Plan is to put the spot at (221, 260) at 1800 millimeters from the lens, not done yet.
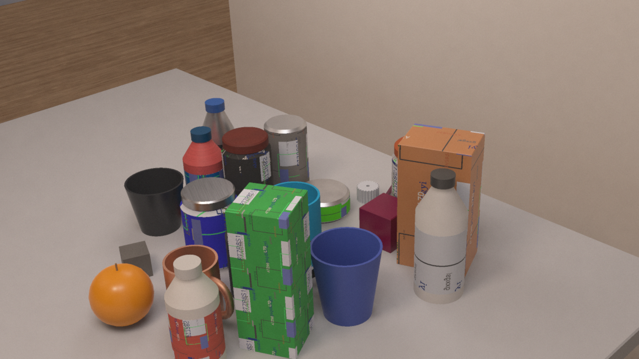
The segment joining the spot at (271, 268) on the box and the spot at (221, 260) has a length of 224 millimeters.
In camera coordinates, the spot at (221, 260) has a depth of 1069 millimeters.
